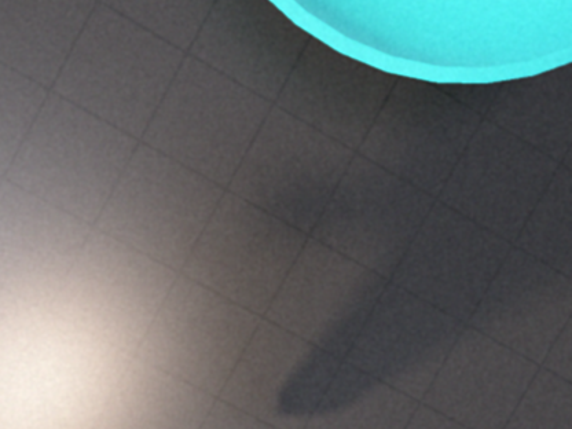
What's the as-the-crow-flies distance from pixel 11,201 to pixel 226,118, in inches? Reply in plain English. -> I get 2.3 in.
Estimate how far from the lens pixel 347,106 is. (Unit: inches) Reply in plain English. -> Around 5.6 in.
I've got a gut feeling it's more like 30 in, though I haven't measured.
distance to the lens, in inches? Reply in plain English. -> Roughly 5.6 in from the viewpoint.
